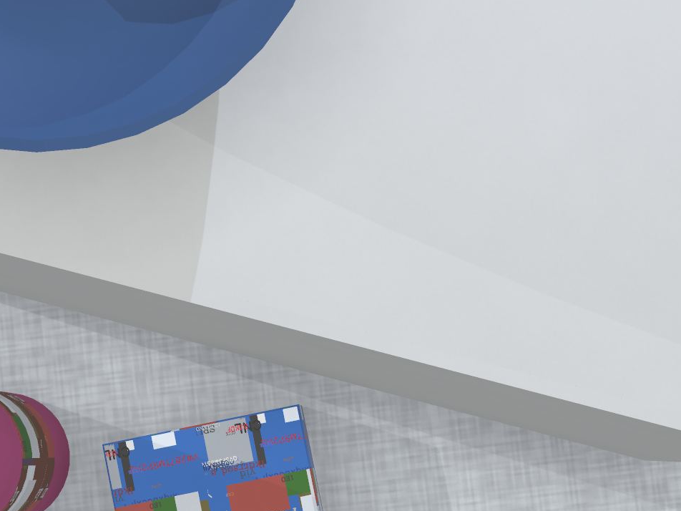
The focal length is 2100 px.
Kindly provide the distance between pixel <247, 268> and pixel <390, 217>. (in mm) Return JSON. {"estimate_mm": 38}
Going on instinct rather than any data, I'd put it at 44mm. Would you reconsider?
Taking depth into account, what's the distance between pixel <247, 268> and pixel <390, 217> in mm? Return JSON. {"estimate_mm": 38}
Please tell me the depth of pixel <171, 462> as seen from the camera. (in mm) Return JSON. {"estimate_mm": 925}
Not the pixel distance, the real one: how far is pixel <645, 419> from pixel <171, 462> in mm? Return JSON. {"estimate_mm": 432}
